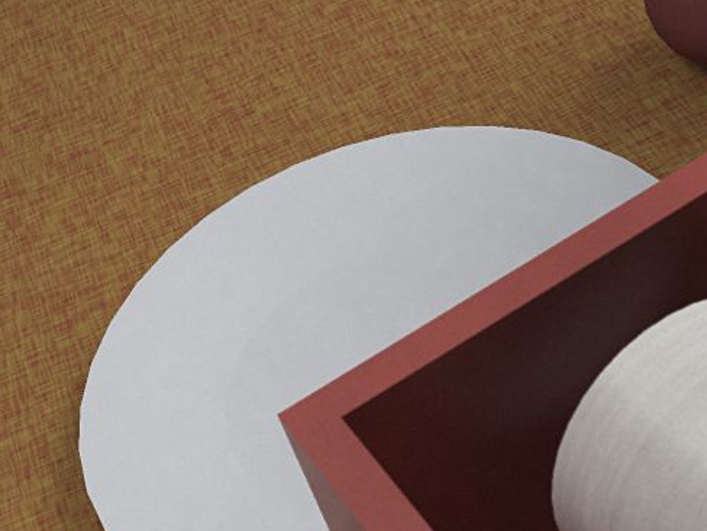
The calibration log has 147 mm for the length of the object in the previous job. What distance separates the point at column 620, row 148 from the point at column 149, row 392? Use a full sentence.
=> From the point at column 620, row 148 to the point at column 149, row 392 it is 216 mm.
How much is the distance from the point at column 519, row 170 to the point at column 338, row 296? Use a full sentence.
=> Taking depth into account, the point at column 519, row 170 and the point at column 338, row 296 are 89 mm apart.
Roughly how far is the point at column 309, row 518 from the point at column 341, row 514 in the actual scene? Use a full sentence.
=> In the real scene, the point at column 309, row 518 and the point at column 341, row 514 are separated by 270 mm, point to point.
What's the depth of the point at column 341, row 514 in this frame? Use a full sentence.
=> The z-distance from the camera to the point at column 341, row 514 is 316 mm.
